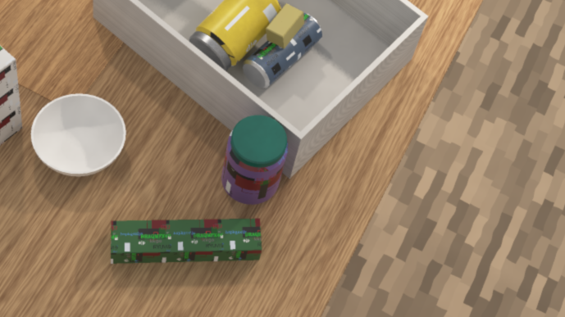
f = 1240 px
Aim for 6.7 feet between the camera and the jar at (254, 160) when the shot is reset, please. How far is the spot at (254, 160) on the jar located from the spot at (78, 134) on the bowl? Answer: 0.9 feet
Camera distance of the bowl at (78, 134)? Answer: 5.8 feet
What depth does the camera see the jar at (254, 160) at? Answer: 5.5 feet
